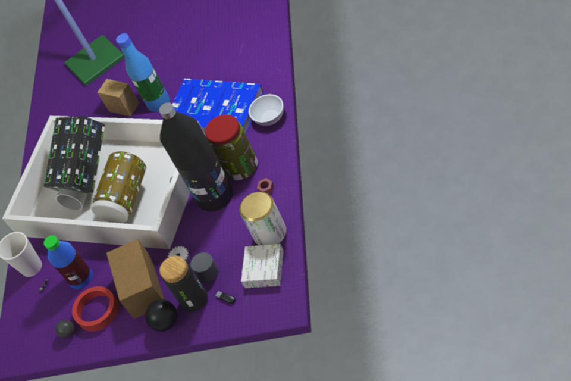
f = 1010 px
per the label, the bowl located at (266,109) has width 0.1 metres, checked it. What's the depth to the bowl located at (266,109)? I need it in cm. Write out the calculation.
Actual size ≈ 10.0 cm (from the question)
Opposite edges: (248, 110), (283, 110)
Size in the image = 283 − 248 = 35 px
Distance from the camera = focal length × actual size / size in the image = 1010 × 10.0 / 35 = 288.6 cm
